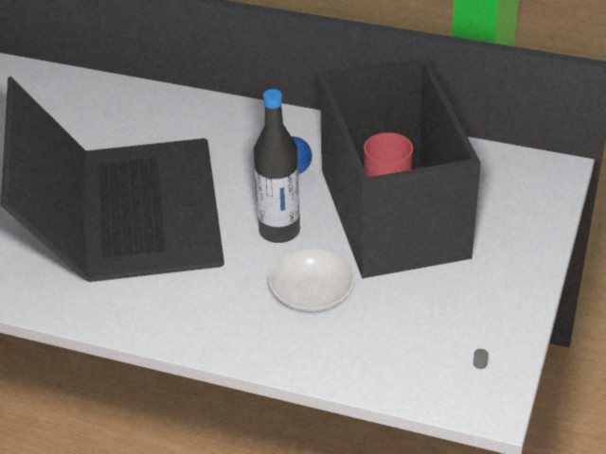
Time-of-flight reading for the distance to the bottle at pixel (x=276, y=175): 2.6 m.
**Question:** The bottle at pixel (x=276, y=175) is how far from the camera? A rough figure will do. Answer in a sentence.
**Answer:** The camera sees the bottle at pixel (x=276, y=175) at a depth of 2.6 m.

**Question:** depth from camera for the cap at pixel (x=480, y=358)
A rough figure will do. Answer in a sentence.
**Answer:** Seen from the camera, the cap at pixel (x=480, y=358) lies at a depth of 2.4 m.

